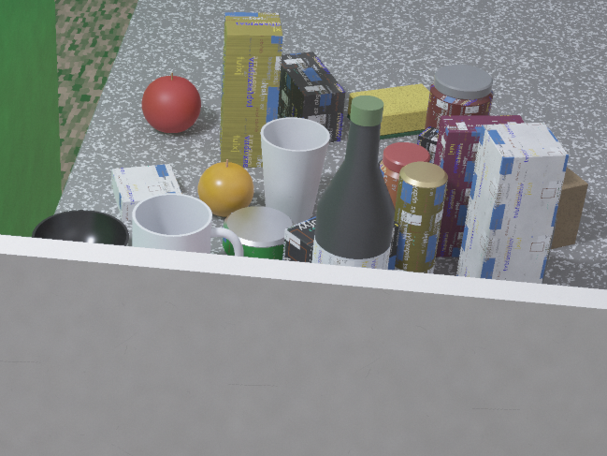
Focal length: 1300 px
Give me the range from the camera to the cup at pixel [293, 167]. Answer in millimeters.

1541 millimeters

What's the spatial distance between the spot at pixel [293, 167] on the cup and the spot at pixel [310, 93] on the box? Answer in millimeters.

212 millimeters

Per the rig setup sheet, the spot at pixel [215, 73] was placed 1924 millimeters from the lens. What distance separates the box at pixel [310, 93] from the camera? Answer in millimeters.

1724 millimeters

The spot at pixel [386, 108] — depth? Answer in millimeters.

1785 millimeters

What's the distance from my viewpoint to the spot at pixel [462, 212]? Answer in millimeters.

1527 millimeters

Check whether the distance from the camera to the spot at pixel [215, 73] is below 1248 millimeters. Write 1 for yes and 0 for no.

0

